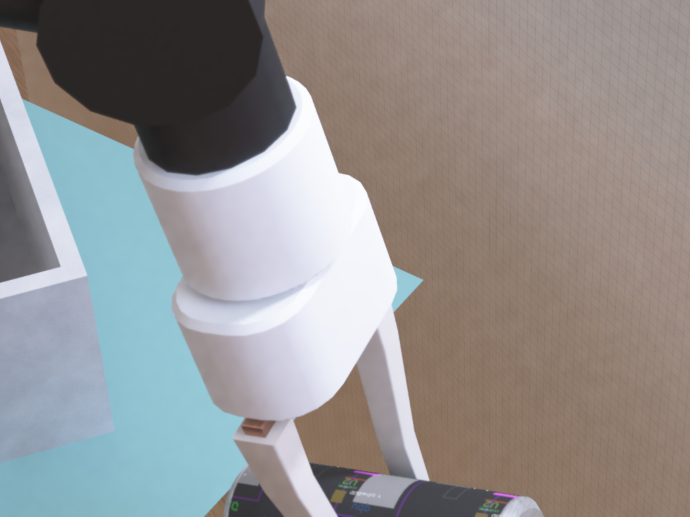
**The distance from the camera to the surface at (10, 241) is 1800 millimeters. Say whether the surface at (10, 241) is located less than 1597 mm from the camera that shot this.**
no

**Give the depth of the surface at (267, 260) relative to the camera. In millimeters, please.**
roughly 1096 mm

